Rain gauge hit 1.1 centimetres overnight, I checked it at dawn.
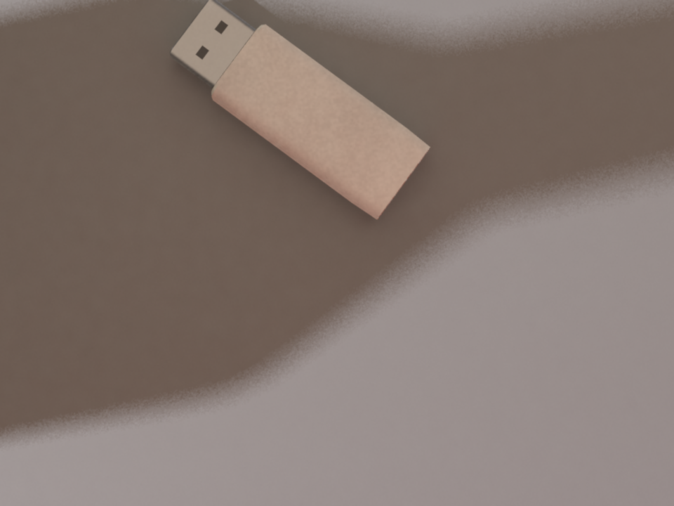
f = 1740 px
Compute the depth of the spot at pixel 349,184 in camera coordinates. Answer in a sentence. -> I'd estimate 34 centimetres.
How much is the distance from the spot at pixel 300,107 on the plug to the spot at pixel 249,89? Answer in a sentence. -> It's about 1 centimetre.
